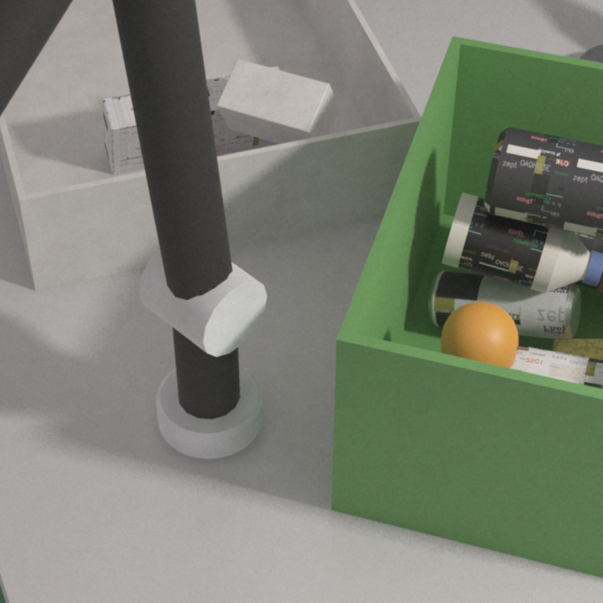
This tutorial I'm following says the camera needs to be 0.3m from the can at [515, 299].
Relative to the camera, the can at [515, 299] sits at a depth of 1.4m.
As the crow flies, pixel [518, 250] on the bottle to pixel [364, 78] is 0.4m.
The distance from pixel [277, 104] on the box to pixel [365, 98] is 0.2m.
